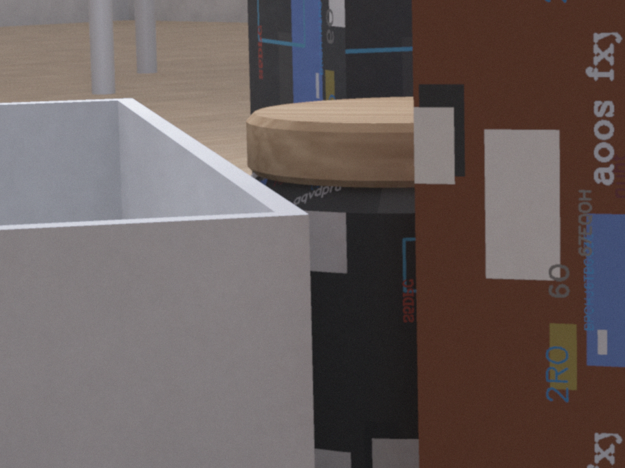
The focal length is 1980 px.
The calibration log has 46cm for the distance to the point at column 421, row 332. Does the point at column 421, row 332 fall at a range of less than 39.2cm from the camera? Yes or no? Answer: No
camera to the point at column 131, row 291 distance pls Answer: 46.9cm
